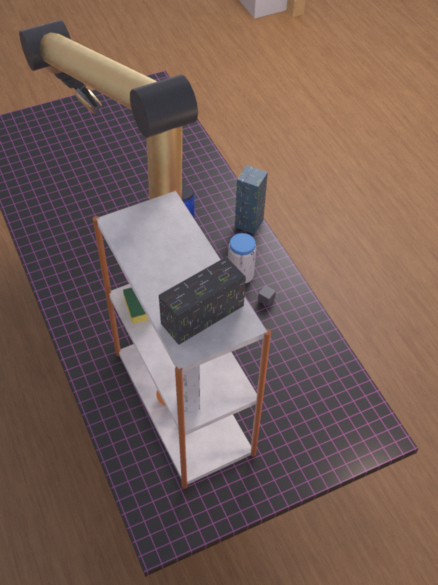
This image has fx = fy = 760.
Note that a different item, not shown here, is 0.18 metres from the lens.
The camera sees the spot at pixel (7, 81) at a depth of 3.85 metres.
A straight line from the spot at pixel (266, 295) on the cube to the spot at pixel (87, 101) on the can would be 0.77 metres long.
